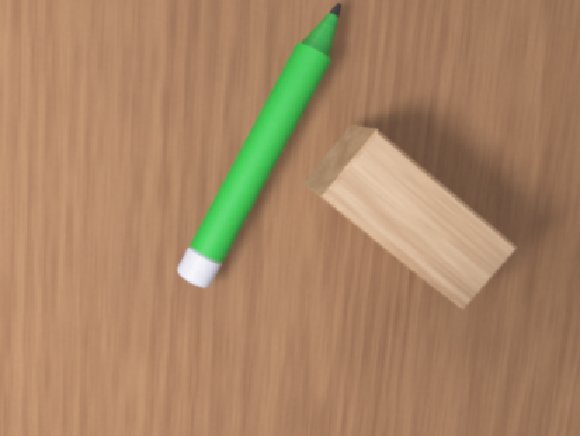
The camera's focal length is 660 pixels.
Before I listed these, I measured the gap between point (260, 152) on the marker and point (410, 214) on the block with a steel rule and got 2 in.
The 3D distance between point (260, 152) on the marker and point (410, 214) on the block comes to 2 in.
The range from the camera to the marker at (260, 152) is 8 in.
